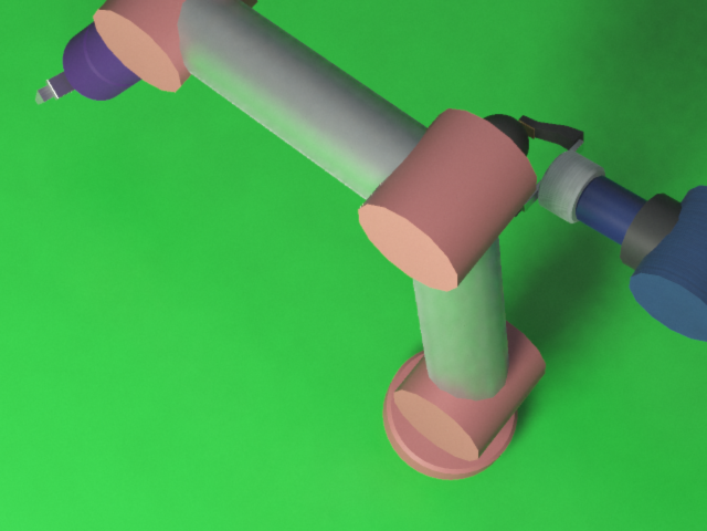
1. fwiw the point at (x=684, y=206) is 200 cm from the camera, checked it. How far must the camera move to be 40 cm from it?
It works out to 160 cm.
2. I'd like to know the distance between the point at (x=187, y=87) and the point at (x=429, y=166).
61 cm
